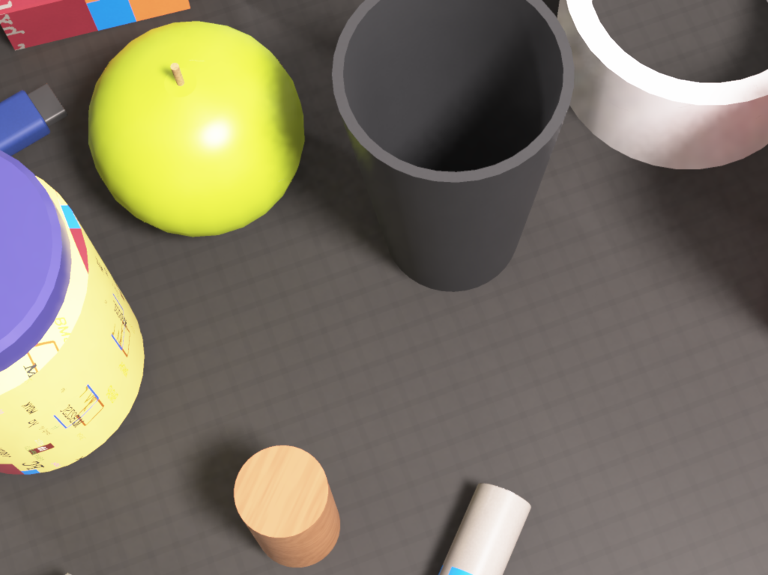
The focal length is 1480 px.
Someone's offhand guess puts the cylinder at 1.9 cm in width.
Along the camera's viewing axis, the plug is 50.9 cm out.
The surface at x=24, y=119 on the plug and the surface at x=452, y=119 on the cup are 15 cm apart.
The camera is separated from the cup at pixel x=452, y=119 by 47.9 cm.
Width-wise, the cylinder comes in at 2.6 cm.
